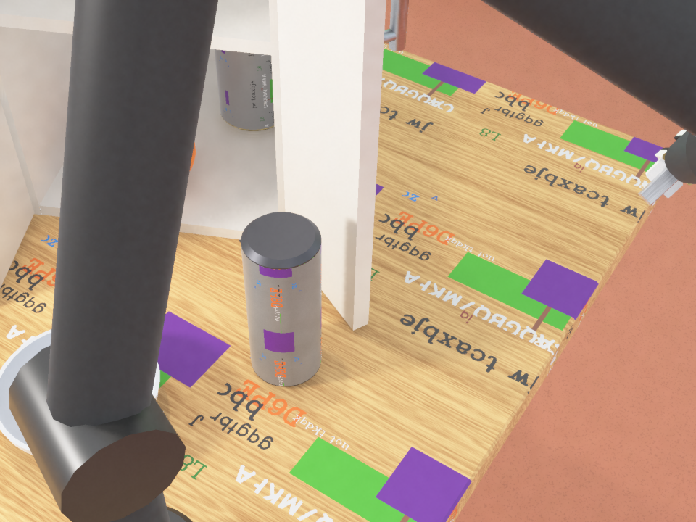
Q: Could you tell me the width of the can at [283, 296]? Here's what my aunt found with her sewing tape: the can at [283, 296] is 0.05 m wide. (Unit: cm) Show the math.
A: Actual span ≈ 5.0 cm (given)
There's nothing to calculate: the width is 5.0 cm.
